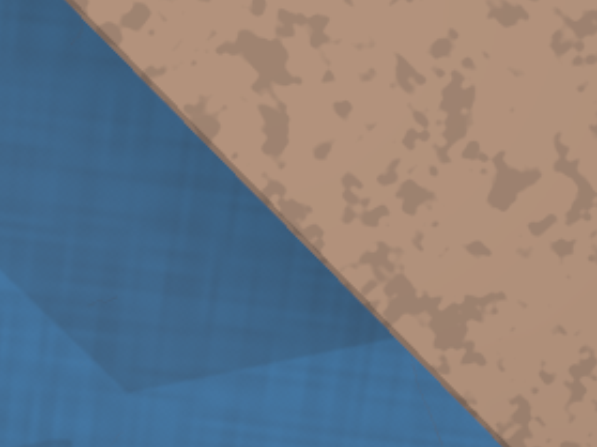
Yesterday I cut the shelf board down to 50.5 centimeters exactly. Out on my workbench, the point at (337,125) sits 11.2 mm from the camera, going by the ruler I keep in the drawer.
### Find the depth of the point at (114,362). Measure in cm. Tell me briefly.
19.1 centimeters from the camera.

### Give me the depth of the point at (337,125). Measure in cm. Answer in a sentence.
It looks closer to 11.2 centimeters, so I'd double-check that 11.2 mm.

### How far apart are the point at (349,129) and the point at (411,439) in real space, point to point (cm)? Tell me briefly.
Estimated: 11.2 centimeters.

